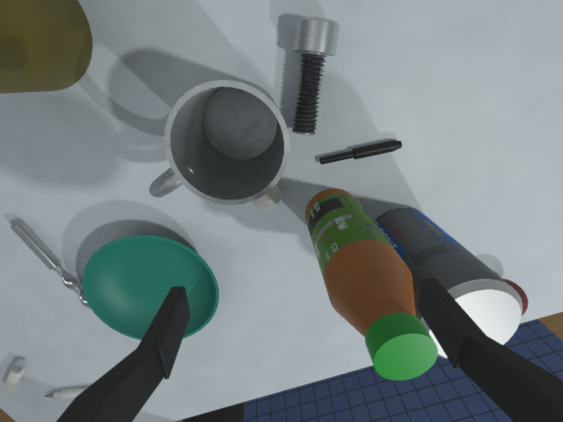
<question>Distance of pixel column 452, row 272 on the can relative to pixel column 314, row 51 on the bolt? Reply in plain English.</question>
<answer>Pixel column 314, row 51 on the bolt and pixel column 452, row 272 on the can are 173mm apart.</answer>
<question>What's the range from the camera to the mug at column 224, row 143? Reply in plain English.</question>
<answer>The z-distance from the camera to the mug at column 224, row 143 is 251mm.</answer>
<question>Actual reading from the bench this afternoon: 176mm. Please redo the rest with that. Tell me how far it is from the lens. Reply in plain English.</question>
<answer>The camera sees the mug at column 224, row 143 at a depth of 176mm.</answer>
